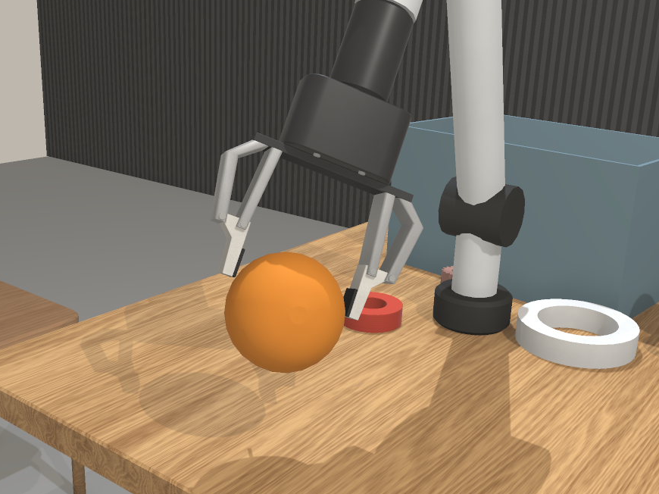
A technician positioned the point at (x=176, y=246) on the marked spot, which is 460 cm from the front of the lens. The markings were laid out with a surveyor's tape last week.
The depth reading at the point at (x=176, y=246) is 460 cm.
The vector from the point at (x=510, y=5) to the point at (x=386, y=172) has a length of 379.4 cm.
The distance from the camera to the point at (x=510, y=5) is 417.3 cm.
